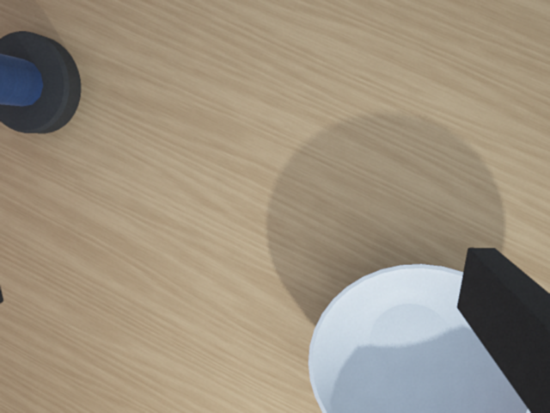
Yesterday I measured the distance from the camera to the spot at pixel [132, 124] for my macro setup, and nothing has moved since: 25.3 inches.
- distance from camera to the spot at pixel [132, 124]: 25.3 inches
